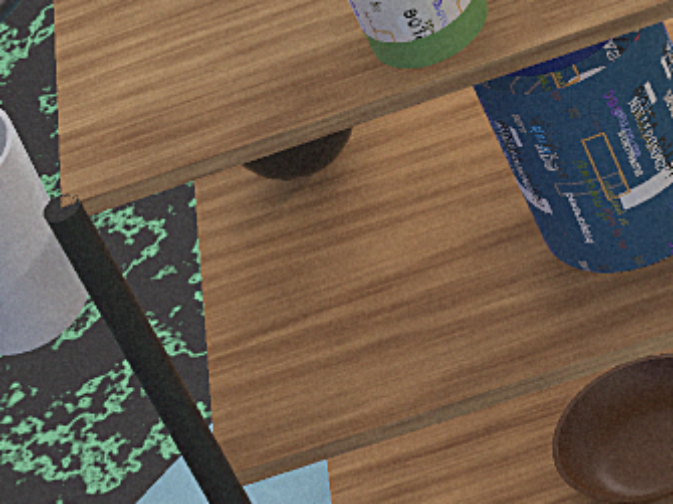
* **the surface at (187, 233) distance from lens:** 358 cm.
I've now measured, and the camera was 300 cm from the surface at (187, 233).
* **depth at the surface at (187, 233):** 300 cm.
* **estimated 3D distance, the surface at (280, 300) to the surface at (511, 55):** 22 cm.
